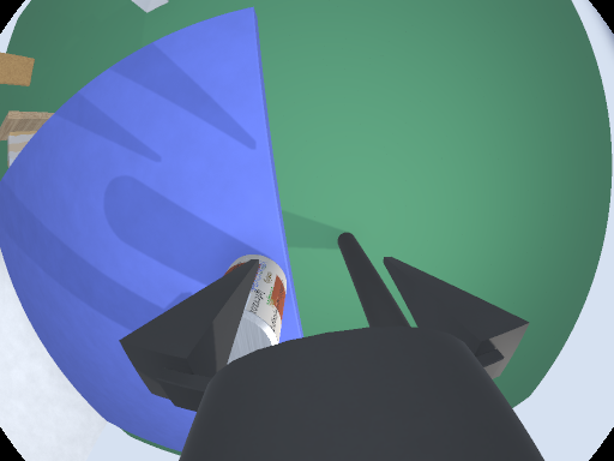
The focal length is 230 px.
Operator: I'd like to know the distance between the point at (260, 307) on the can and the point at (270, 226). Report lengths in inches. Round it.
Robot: around 4 inches
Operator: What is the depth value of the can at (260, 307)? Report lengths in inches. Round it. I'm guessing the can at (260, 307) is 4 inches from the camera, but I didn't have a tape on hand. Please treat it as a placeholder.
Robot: around 7 inches
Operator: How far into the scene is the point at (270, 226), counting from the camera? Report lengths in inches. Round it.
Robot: around 10 inches
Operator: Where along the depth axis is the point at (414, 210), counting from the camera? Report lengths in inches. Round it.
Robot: around 42 inches
